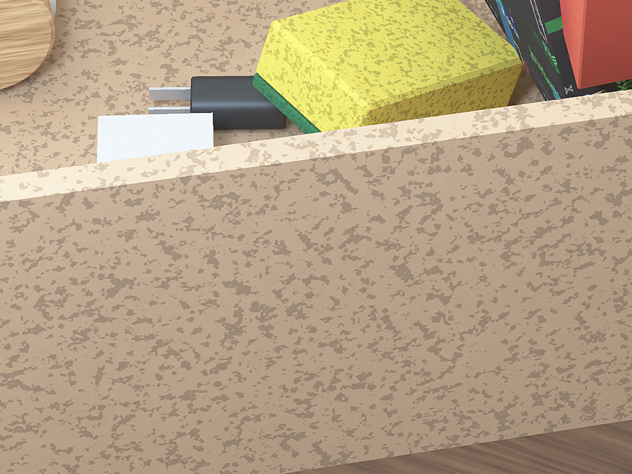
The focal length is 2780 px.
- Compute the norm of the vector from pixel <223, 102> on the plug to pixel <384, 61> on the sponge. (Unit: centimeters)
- 8 centimeters
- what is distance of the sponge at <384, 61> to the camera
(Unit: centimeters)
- 117.2 centimeters
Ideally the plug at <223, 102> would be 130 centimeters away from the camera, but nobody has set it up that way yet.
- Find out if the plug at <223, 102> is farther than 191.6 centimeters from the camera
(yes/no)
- no
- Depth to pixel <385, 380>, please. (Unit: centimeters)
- 106.3 centimeters
